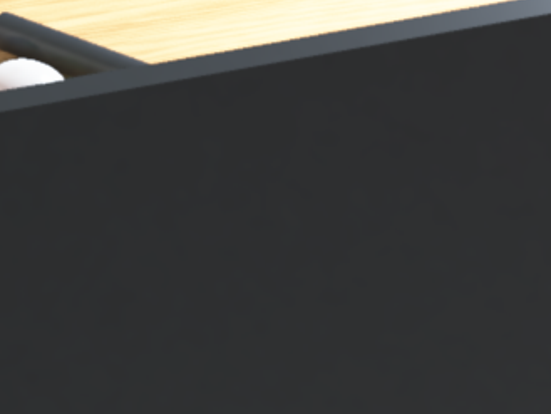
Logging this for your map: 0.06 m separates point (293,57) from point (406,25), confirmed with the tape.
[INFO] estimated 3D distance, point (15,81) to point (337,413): 0.43 m
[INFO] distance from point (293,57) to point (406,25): 0.06 m
